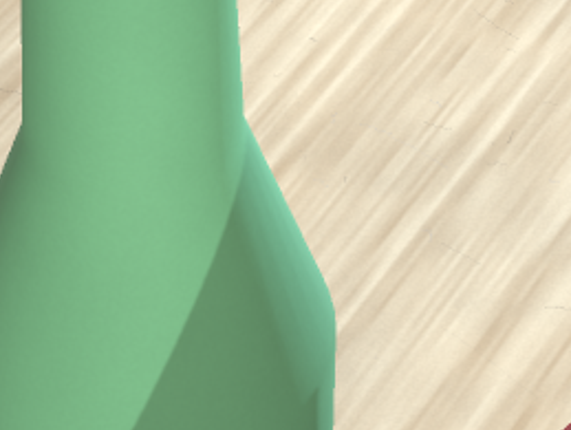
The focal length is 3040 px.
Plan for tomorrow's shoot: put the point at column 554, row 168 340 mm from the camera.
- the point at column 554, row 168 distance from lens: 701 mm.
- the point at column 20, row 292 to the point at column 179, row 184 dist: 30 mm.
